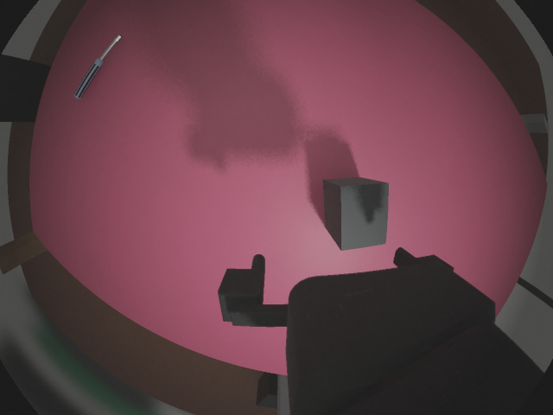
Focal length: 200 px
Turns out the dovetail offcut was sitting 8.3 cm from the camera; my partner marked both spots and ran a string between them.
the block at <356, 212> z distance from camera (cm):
14.9
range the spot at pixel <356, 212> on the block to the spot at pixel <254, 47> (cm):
20.9
